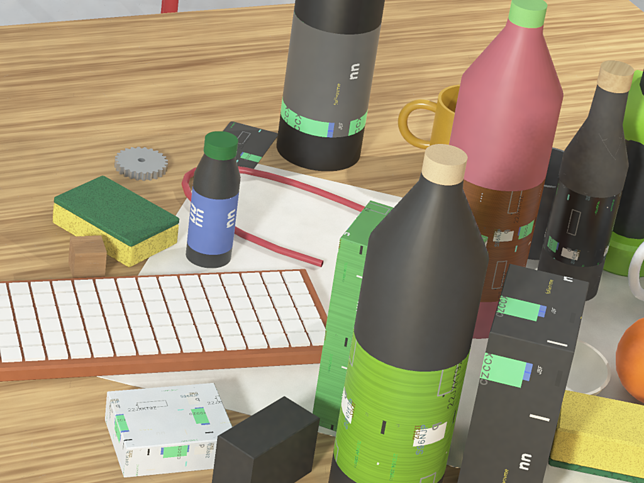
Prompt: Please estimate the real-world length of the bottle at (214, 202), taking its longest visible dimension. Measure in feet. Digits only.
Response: 0.4

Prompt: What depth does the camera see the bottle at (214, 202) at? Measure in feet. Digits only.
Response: 5.4

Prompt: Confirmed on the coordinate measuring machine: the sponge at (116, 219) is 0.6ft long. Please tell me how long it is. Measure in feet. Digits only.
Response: 0.6

